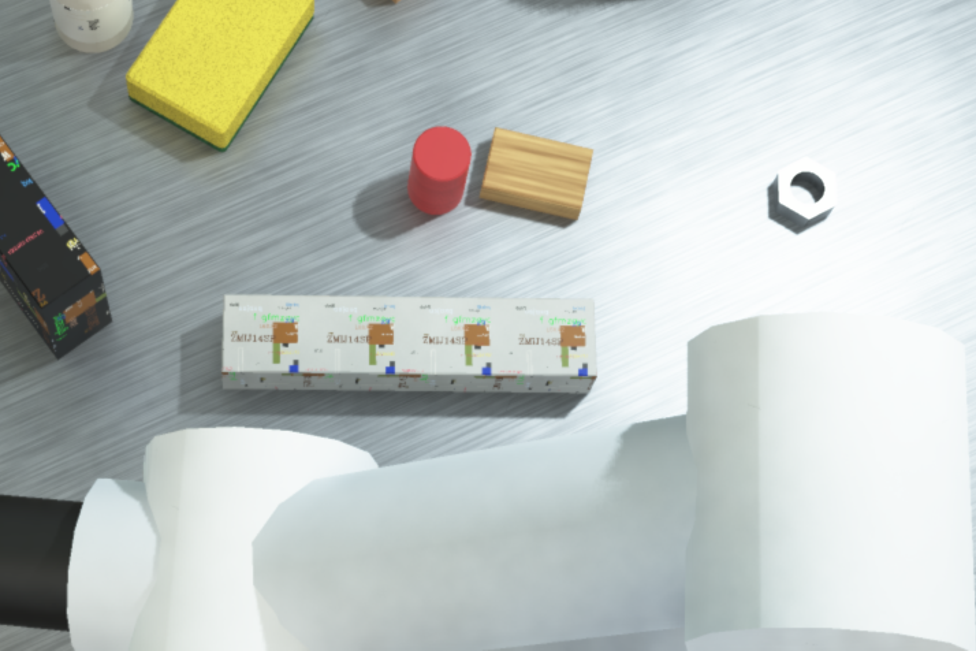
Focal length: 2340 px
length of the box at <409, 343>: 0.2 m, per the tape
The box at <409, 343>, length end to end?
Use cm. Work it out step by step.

True size = 20.0 cm (from the question)
No estimate is needed, so the answer is 20.0 cm.
